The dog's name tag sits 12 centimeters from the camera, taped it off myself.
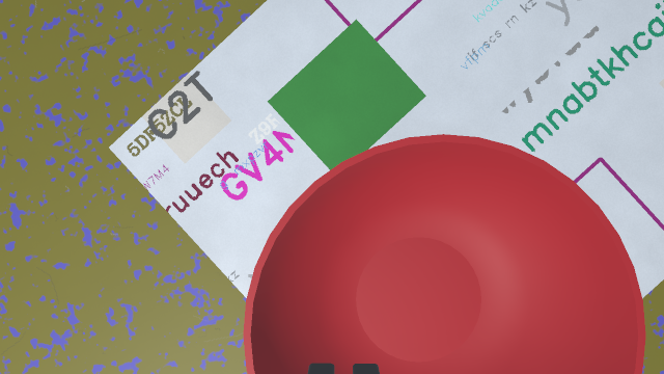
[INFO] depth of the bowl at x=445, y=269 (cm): 21
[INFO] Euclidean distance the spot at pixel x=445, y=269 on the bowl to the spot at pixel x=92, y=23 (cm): 23
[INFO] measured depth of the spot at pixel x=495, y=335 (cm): 21
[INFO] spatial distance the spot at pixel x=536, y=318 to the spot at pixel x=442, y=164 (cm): 9
